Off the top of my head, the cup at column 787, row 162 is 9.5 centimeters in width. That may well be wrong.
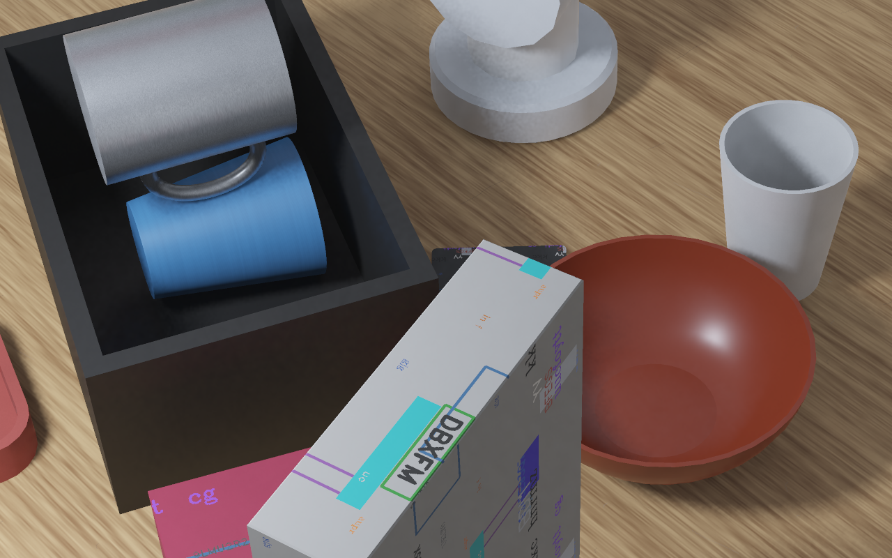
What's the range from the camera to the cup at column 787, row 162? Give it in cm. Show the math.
Actual size: about 7.4 cm
Edge pixels: (722, 176), (840, 212)
Apparent size = sqrt((840 - 722)^2 + (212 - 176)^2) = 123 px
Focal length: about 2050 px
Distance from the camera = focal length * actual size / apparent size = 2050 * 7.4 / 123 = 123.3 cm
